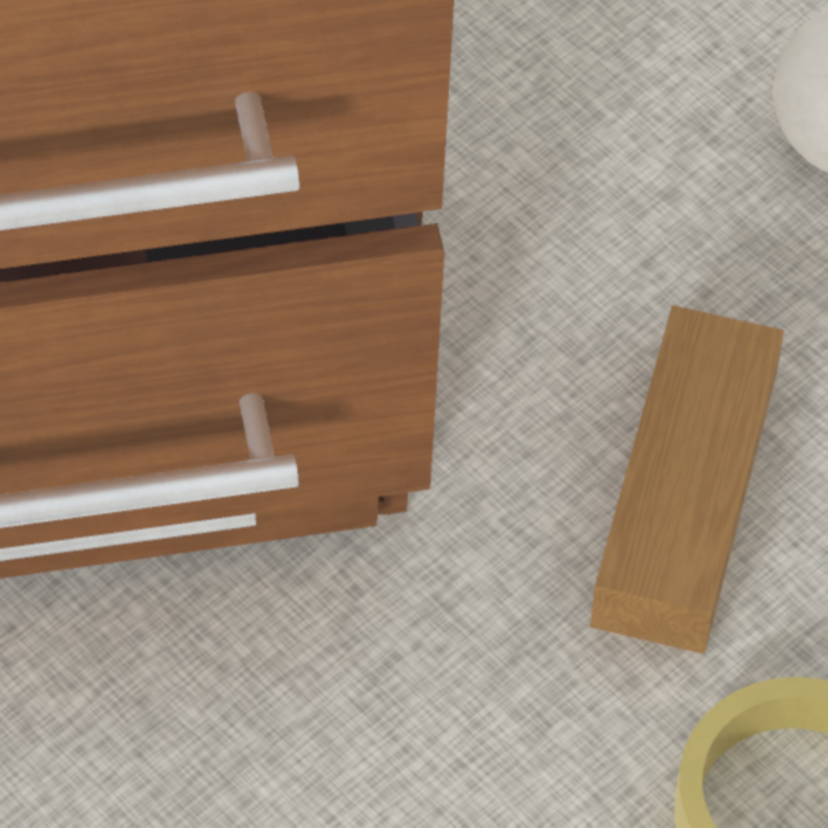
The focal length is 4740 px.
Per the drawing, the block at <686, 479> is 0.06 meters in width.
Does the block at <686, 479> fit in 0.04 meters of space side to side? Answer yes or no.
No
